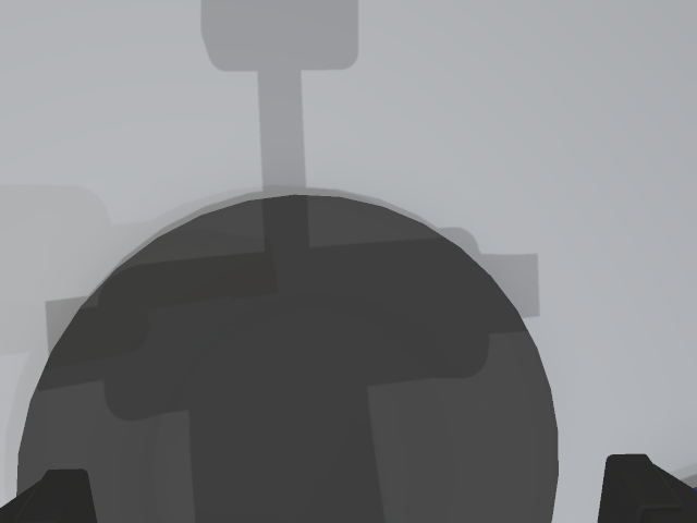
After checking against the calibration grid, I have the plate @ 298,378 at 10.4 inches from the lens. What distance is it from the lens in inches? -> 10.4 inches
